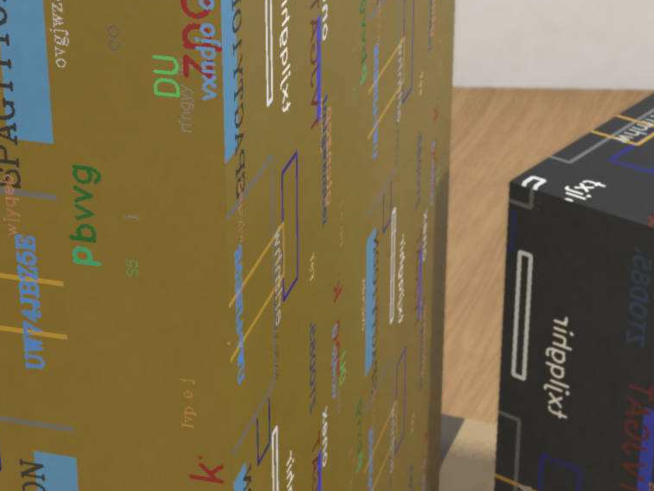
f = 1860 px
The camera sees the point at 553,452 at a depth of 488 mm.
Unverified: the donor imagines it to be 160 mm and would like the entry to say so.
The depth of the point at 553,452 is 488 mm.
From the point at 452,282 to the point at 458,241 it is 115 mm.
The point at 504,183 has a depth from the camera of 2629 mm.
